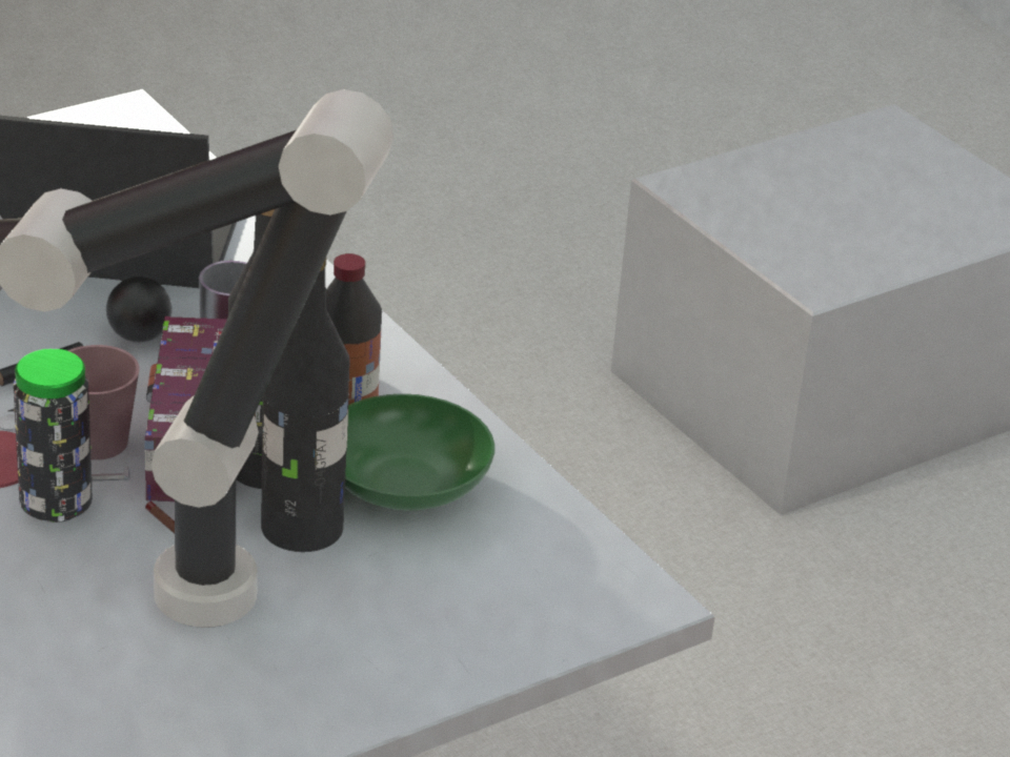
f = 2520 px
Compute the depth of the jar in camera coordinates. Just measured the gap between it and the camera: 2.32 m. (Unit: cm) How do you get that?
Depth = 232.0 cm (as stated)
Answer: 232.0 cm
